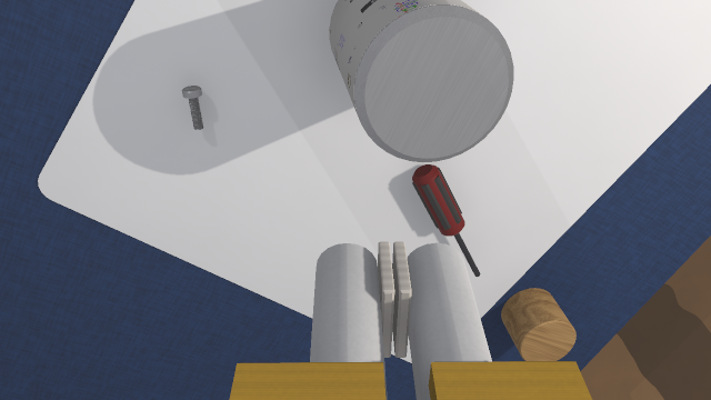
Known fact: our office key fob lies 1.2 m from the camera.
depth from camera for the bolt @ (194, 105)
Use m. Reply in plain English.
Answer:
Roughly 0.353 m.
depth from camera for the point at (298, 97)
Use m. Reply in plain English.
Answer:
0.369 m or so.
